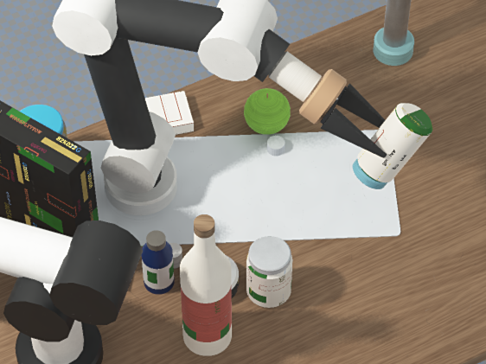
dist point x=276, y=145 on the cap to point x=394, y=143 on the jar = 1.3 ft
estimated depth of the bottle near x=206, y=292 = 7.8 ft
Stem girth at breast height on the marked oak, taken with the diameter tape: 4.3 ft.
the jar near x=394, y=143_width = 0.2 ft
